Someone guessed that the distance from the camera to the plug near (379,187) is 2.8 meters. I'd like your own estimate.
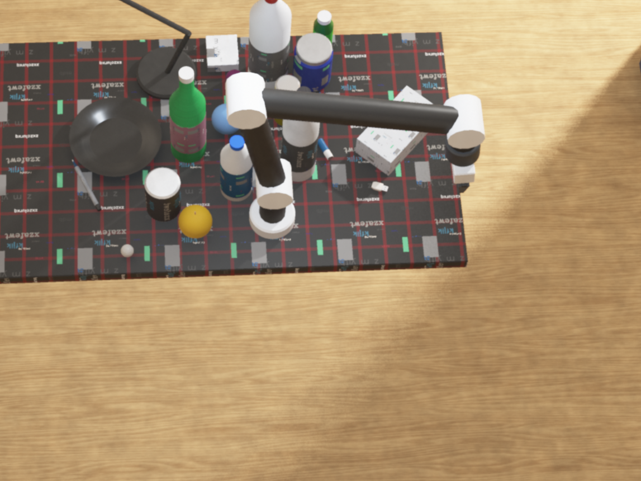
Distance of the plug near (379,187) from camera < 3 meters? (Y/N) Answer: N
